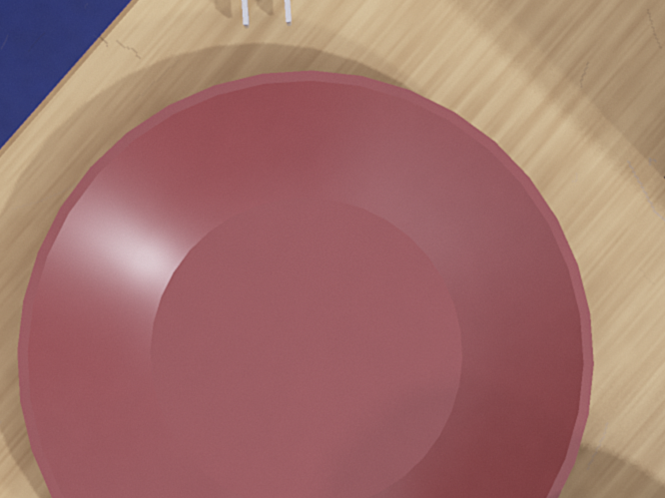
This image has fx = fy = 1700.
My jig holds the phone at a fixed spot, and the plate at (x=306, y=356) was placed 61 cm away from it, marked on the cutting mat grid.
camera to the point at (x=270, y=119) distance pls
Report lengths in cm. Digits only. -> 59
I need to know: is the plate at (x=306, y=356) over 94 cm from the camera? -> No
